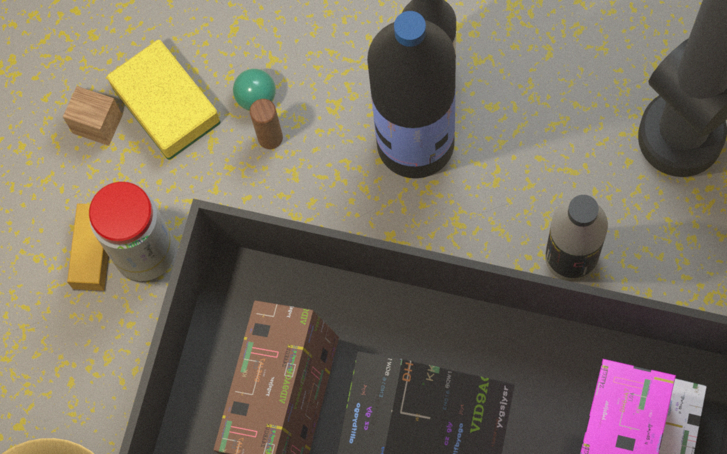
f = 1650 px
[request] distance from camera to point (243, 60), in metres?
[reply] Point (243, 60) has a depth from the camera of 1.9 m.
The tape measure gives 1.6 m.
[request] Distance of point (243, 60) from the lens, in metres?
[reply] The distance from the camera to point (243, 60) is 1.6 m.
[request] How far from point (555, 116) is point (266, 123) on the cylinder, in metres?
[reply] The vector from point (266, 123) on the cylinder to point (555, 116) has a length of 0.28 m.
